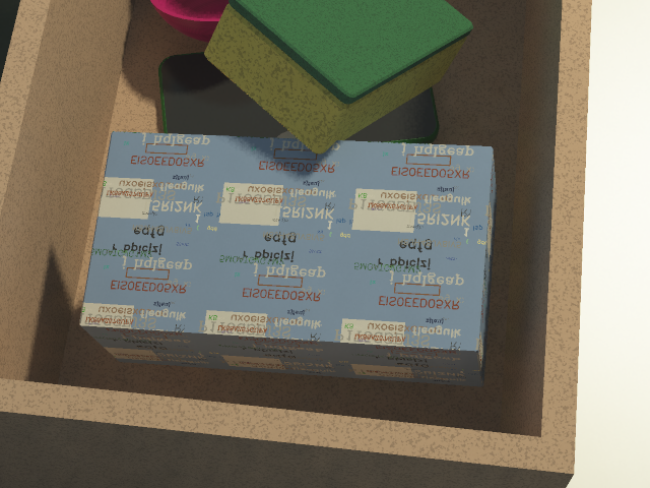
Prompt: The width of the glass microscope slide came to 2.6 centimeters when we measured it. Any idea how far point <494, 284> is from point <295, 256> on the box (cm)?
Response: around 18 centimetres

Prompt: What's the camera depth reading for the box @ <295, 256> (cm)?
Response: around 62.6 centimetres

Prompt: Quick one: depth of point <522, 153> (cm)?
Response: around 77.2 centimetres

